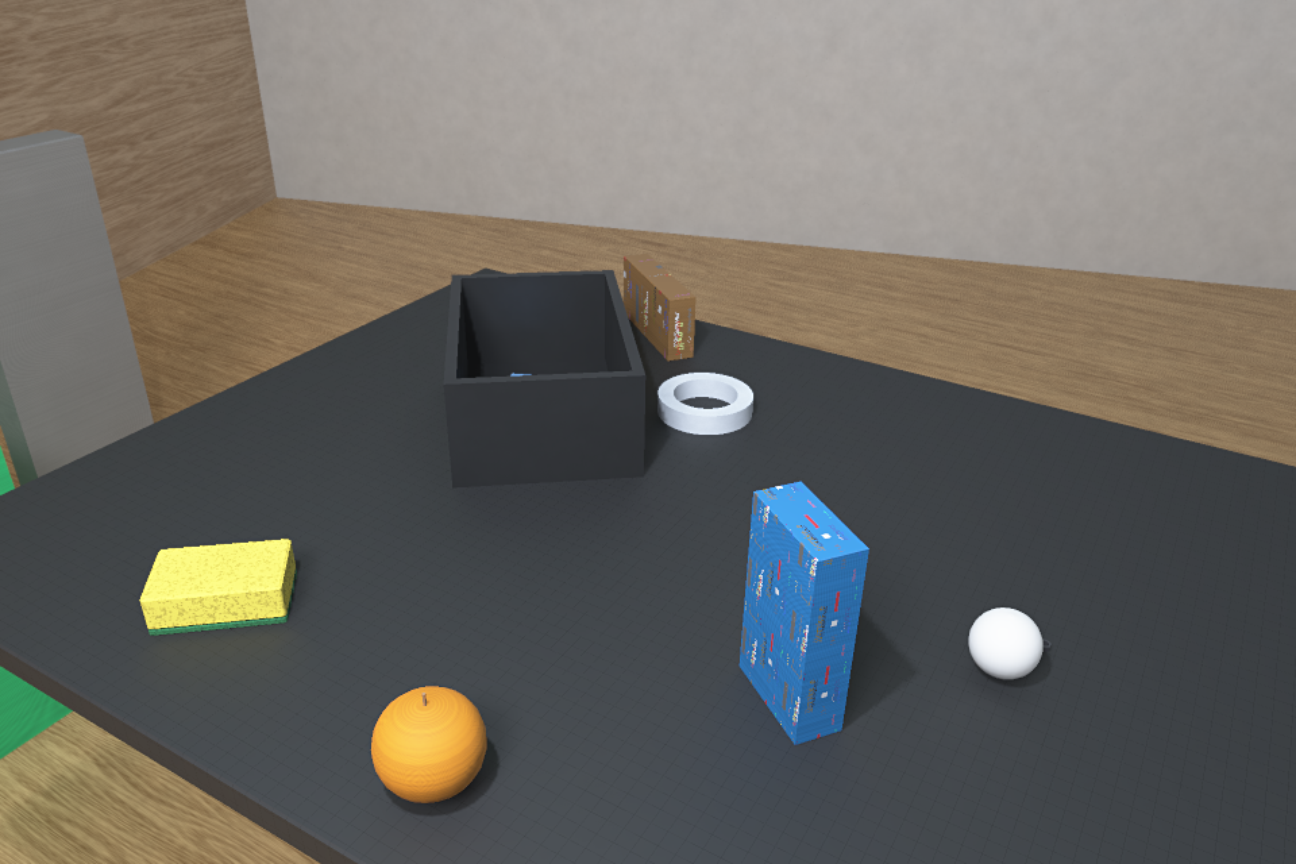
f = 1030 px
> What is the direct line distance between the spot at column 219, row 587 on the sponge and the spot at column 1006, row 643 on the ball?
639 millimetres
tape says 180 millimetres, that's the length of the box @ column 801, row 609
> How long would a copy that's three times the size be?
540 millimetres
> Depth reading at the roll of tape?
1123 millimetres
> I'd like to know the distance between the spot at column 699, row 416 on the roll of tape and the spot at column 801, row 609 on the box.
453 millimetres
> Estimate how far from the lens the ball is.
775 millimetres
